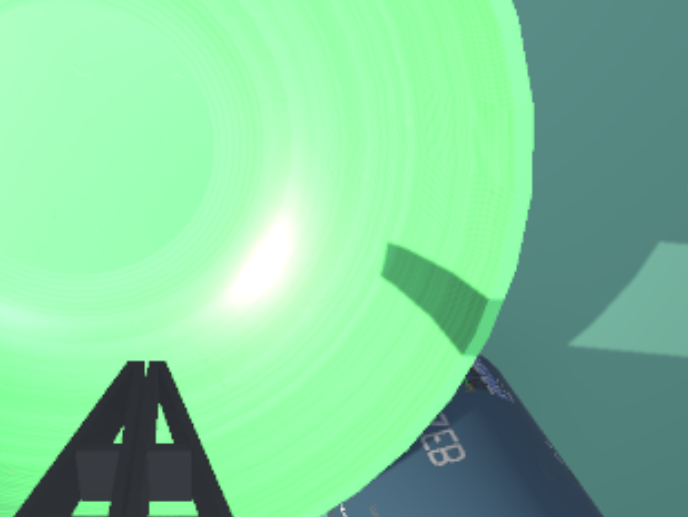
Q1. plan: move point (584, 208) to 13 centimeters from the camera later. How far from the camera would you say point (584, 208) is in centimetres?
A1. 21 centimeters

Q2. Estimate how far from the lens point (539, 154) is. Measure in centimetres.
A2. 20 centimeters

